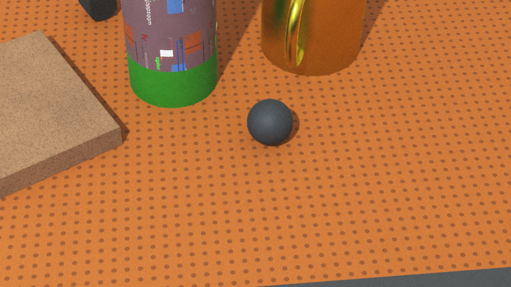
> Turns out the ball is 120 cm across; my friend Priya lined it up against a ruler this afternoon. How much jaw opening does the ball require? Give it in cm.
It looks closer to 3.6 cm, so I'd double-check that 120 cm.
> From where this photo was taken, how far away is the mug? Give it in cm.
approximately 72.9 cm
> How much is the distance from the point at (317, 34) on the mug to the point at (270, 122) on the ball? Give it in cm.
approximately 10 cm
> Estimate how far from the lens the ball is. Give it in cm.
approximately 67.6 cm
